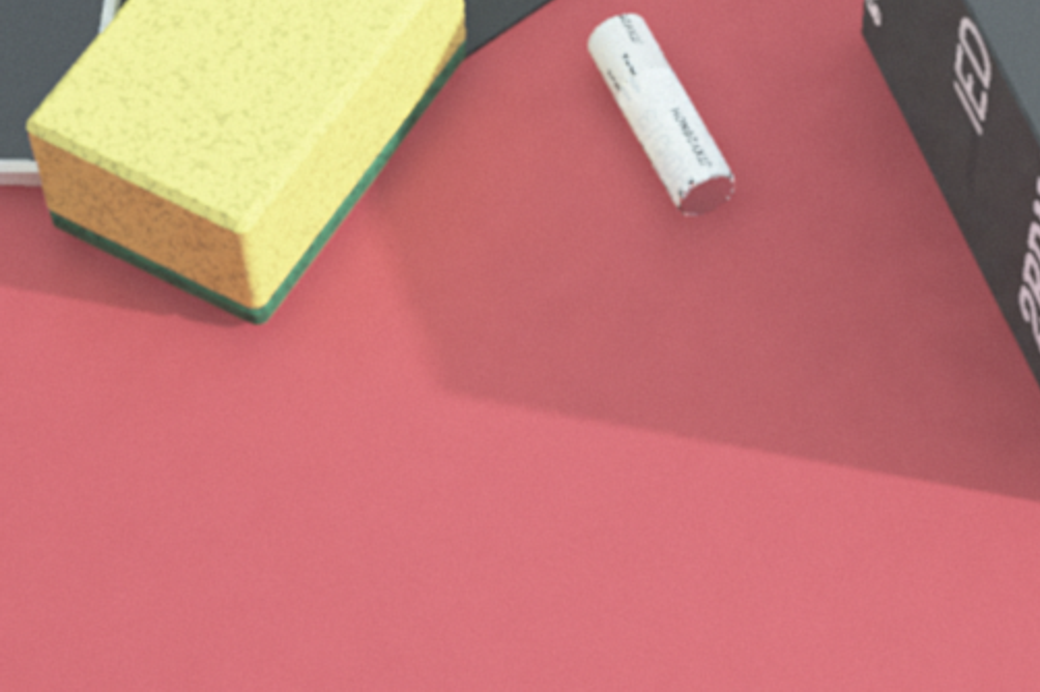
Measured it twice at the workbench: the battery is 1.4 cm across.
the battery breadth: 1.4 cm
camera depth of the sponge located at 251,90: 74.8 cm
